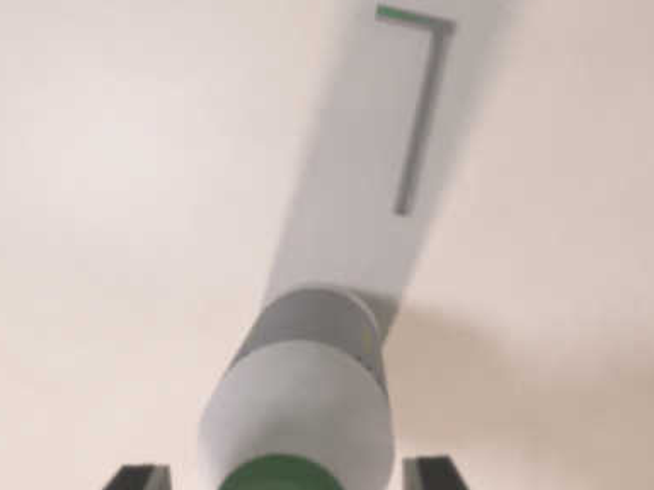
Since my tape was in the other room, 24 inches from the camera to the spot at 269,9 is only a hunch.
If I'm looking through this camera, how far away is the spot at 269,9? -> 11 inches
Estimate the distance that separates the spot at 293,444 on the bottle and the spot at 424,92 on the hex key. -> 6.4 inches
